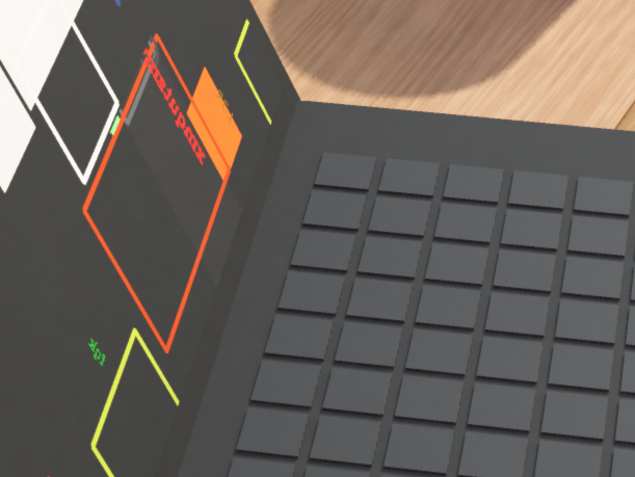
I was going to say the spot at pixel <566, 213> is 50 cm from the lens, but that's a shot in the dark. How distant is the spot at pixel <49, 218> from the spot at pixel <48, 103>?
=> 3.1 cm
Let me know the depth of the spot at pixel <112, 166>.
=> 60.1 cm
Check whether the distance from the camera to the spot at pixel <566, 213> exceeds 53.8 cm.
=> Yep
